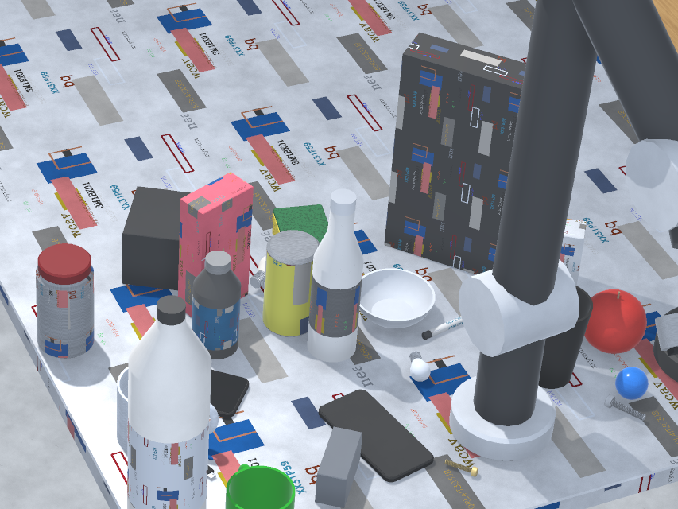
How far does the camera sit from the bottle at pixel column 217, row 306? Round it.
2.7 m
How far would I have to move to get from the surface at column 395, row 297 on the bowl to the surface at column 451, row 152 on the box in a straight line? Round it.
0.2 m
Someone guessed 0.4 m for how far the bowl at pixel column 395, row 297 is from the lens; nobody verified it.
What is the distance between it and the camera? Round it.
2.9 m
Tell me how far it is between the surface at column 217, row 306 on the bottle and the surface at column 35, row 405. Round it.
1 m
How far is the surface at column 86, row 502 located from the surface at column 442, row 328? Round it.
0.8 m
